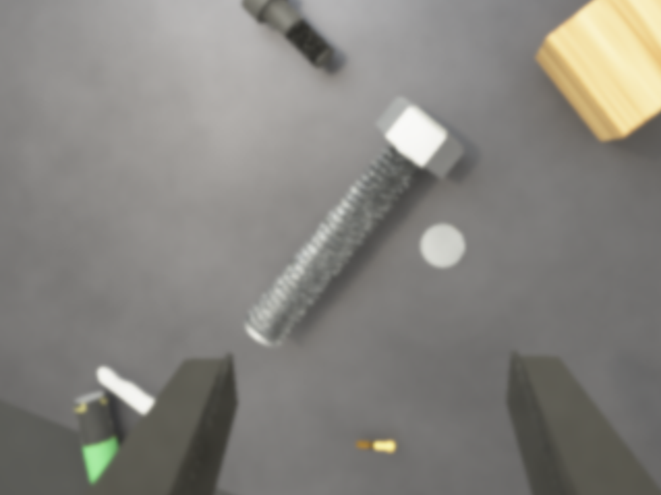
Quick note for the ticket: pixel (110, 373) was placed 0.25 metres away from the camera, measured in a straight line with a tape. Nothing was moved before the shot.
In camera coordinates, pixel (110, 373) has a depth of 0.25 metres.
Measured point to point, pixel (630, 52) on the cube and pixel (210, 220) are 0.147 metres apart.
